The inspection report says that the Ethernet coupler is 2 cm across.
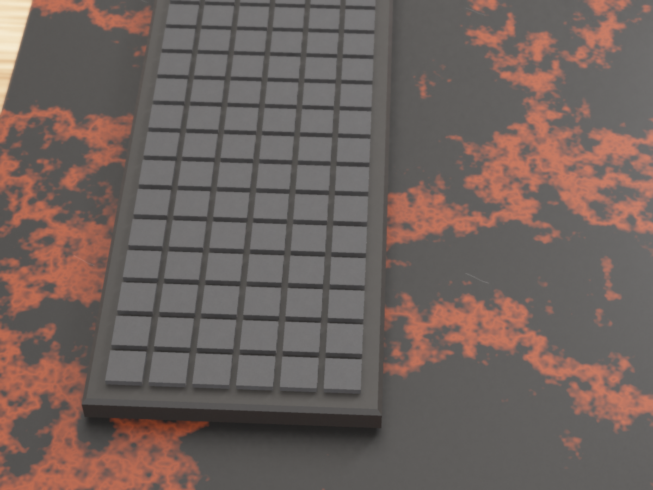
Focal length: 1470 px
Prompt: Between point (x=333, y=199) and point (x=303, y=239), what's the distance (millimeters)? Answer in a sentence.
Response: The 3D distance between point (x=333, y=199) and point (x=303, y=239) comes to 31 mm.

